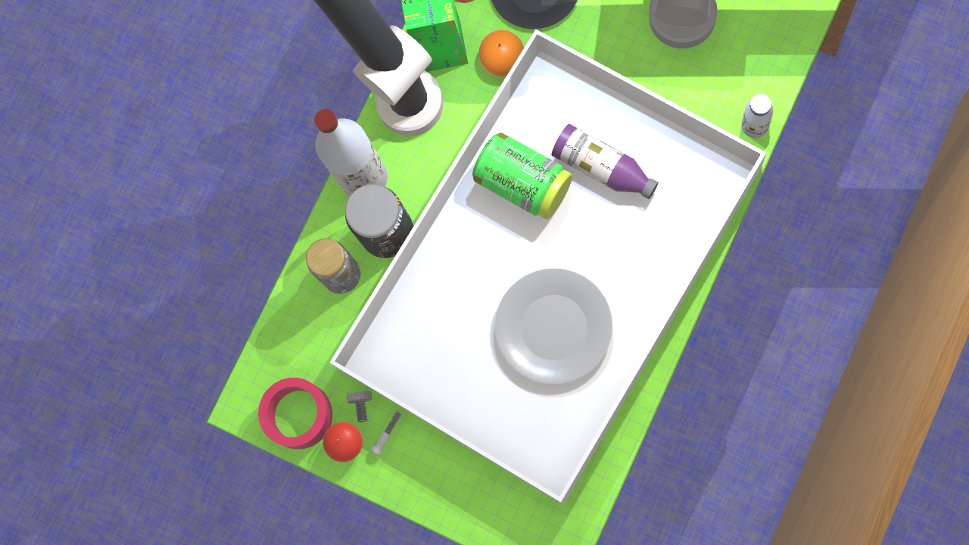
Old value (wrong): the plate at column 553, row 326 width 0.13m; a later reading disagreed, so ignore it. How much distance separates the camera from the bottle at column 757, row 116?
2.2m
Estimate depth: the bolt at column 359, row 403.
2.23m
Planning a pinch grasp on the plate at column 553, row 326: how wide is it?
0.18m
